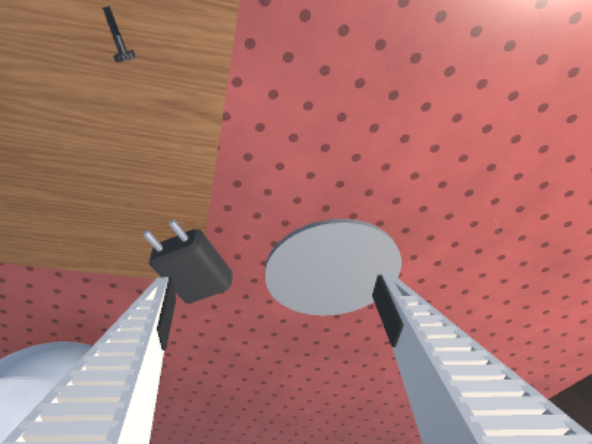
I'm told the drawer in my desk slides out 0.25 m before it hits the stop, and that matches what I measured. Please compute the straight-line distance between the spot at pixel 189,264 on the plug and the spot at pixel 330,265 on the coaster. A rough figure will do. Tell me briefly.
0.1 m or so.
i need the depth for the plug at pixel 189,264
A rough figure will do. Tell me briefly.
The plug at pixel 189,264 sits about 0.21 m away.
